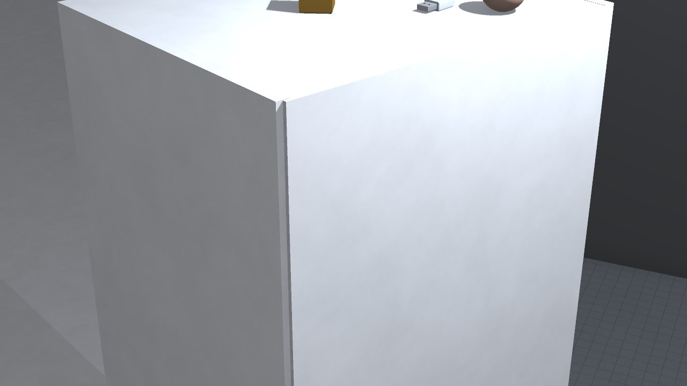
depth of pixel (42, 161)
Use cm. Along the camera's viewing axis, pixel (42, 161) is 366.8 centimetres out.
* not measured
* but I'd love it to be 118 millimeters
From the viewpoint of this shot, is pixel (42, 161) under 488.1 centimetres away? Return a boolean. True
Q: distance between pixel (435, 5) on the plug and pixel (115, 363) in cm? A straight line from pixel (435, 5) on the plug to pixel (115, 363) would be 48.4 centimetres long.
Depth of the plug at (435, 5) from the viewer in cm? The range from the camera to the plug at (435, 5) is 85.2 centimetres.
